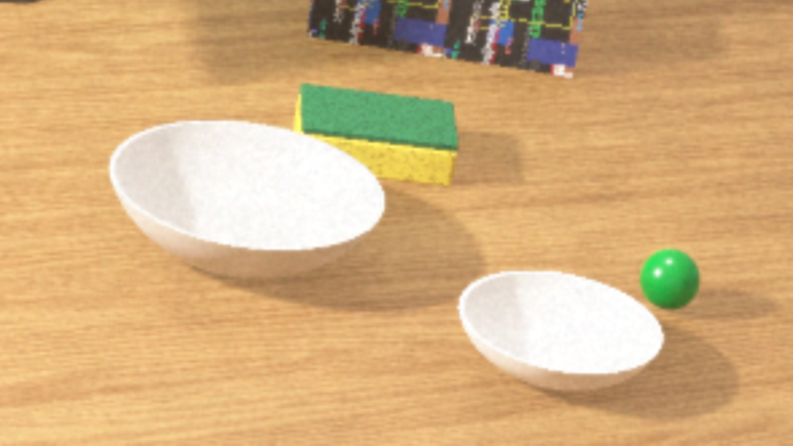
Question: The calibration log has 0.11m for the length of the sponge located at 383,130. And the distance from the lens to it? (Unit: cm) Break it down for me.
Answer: Actual span = 11.0 cm (from the question)
Edge pixels: (294, 124), (459, 145)
Span in the image = √((459 − 294)² + (145 − 124)²) = 166 px
Focal length ≈ 3800 px
Distance from the camera = focal length × actual span / span in the image = 3800 × 11.0 / 166 = 251.8 cm
